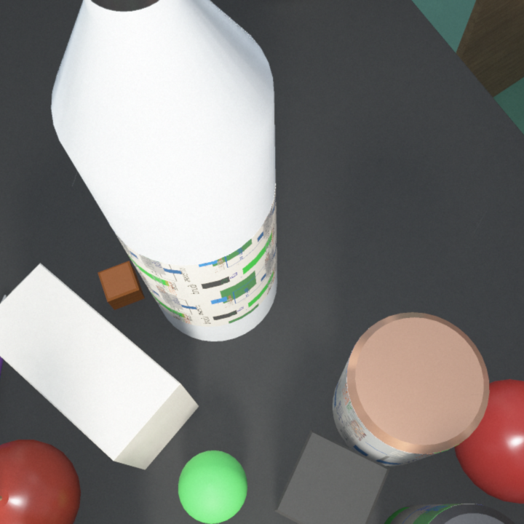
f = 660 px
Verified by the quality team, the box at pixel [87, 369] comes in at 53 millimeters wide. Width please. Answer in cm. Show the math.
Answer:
True size = 5.3 cm (from the question)
There's nothing to calculate: the width is 5.3 cm.
